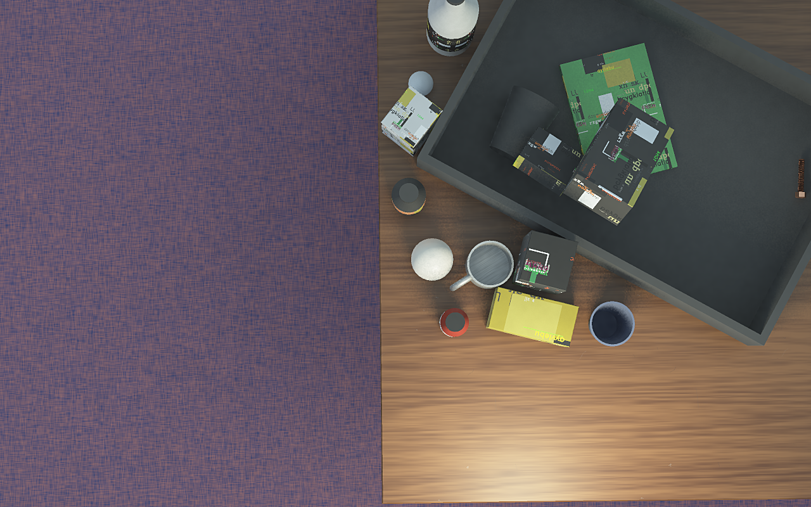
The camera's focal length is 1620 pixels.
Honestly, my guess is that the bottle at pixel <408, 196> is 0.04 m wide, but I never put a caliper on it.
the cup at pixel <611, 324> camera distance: 2.58 m
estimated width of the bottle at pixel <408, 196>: 0.05 m
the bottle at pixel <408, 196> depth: 2.48 m
